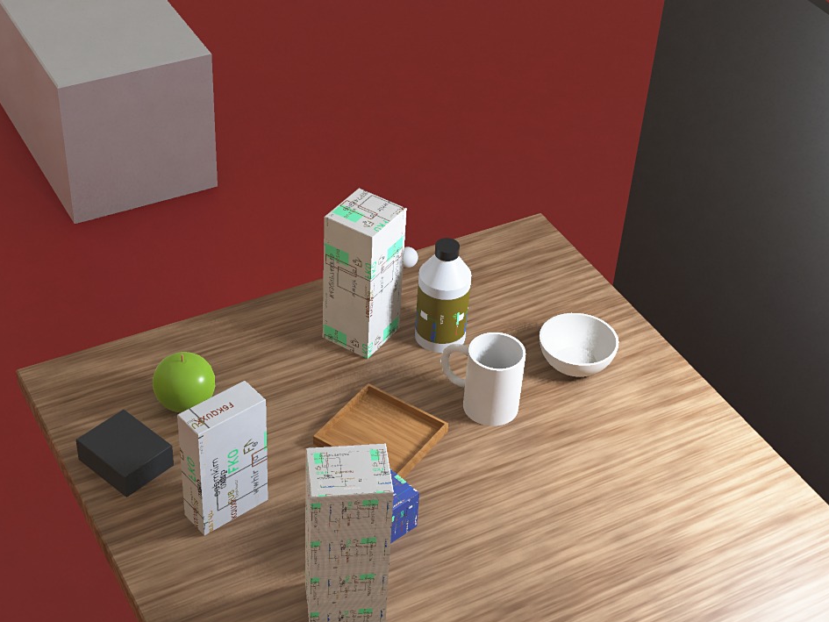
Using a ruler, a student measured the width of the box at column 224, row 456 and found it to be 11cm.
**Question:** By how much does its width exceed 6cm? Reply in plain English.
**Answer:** That would be 5cm.

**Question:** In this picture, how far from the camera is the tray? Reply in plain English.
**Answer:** The tray is at a depth of 202cm.

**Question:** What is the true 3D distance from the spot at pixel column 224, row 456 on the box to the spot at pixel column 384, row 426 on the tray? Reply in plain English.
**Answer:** The 3D distance between the spot at pixel column 224, row 456 on the box and the spot at pixel column 384, row 426 on the tray comes to 29cm.

